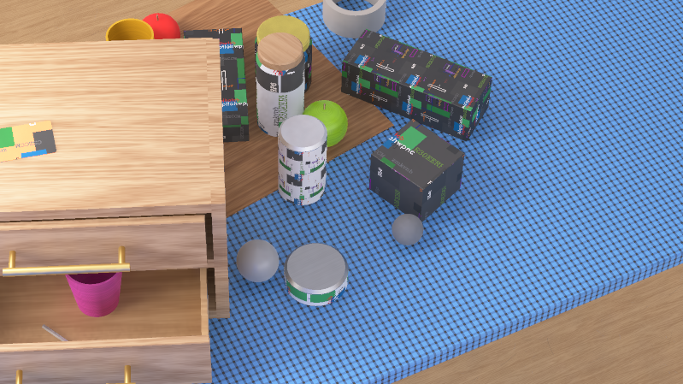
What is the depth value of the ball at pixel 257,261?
225 cm

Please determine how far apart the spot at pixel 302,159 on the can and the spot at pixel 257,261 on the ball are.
15 cm

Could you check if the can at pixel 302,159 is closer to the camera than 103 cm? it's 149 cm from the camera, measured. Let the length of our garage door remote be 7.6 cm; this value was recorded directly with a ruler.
No

